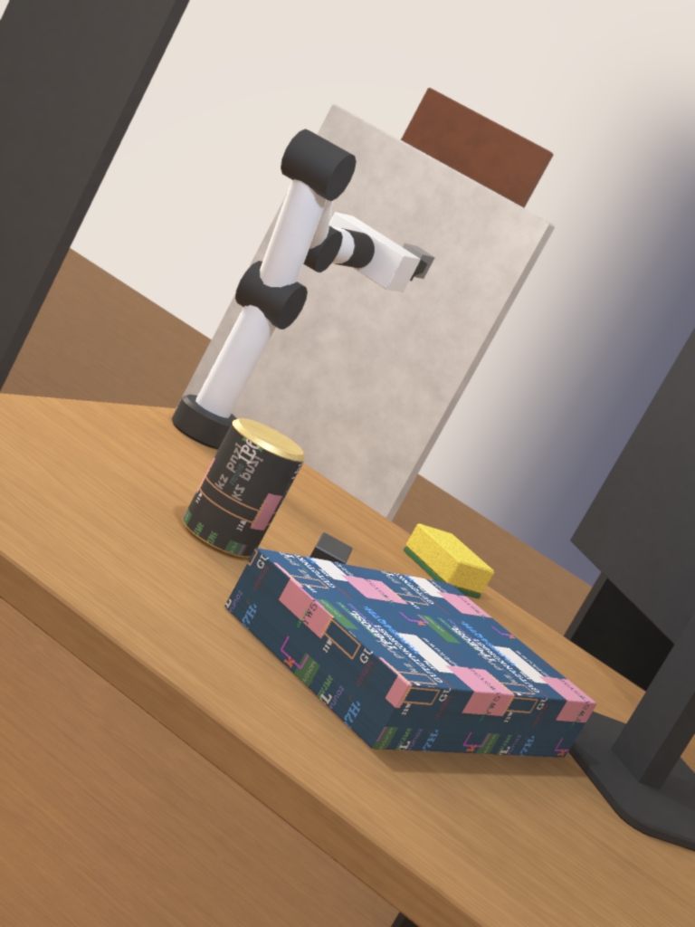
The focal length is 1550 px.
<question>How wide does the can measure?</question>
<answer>Probably around 73 millimeters.</answer>
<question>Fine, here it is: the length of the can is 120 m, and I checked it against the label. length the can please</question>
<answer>About 123 millimeters, going by the photo. Is 120 m a typo?</answer>
